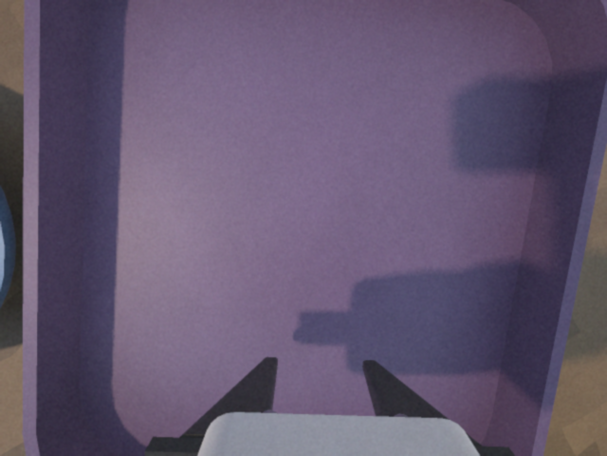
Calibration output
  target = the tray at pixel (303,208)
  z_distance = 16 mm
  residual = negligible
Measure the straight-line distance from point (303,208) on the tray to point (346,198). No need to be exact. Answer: about 2 centimeters
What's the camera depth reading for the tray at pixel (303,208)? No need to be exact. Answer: That 16 mm doesn't fit this picture. I'd estimate 16 centimeters.
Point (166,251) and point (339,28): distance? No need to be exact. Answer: about 13 centimeters
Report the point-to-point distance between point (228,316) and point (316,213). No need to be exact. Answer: about 7 centimeters
